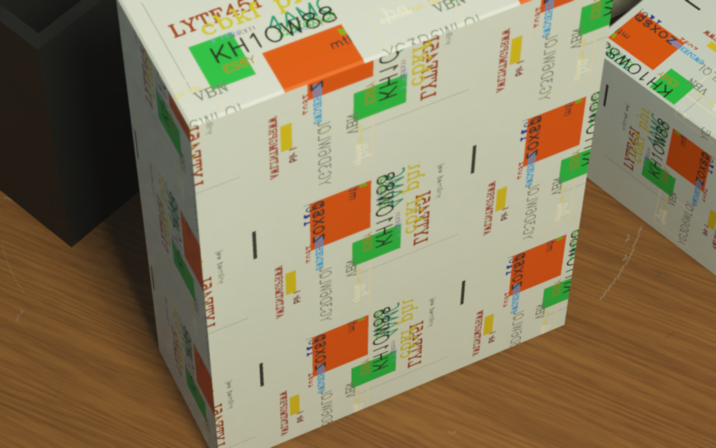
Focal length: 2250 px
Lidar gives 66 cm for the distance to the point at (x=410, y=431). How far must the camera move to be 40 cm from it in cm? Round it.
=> 26 cm
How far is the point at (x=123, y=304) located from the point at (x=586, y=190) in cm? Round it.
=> 15 cm
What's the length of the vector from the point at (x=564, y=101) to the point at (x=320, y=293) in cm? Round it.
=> 8 cm
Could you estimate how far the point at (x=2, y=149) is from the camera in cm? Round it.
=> 69 cm
